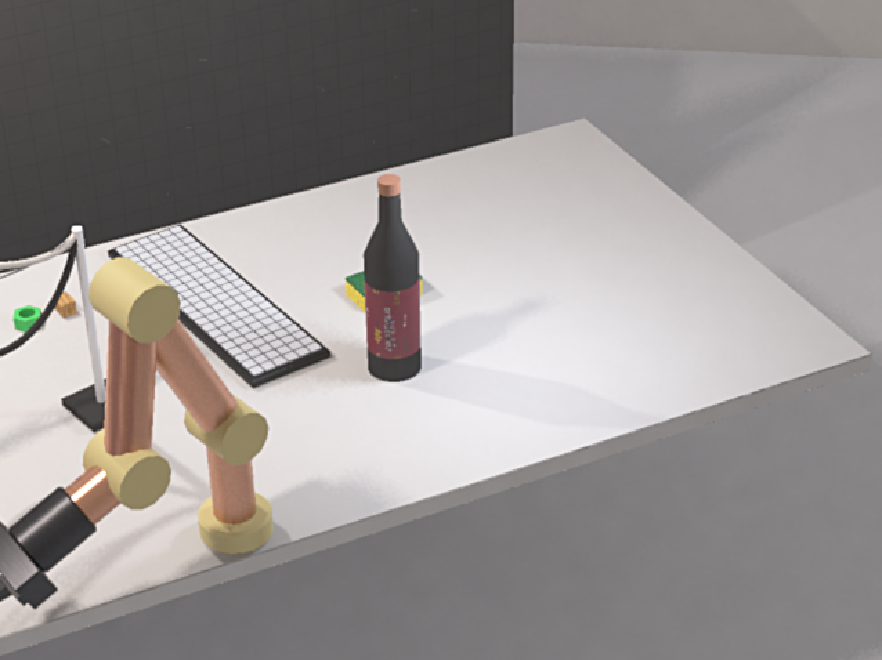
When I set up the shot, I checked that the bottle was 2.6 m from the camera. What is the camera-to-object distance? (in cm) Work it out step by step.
Distance from the camera = 260.0 cm (your figure)
So the depth is 260.0 cm.
